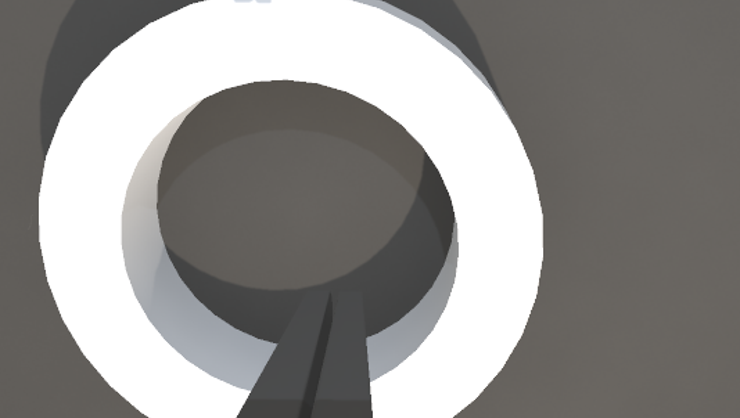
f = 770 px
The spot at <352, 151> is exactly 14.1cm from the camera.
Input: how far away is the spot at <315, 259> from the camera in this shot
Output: 14.8cm
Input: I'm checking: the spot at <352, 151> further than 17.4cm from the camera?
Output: nope
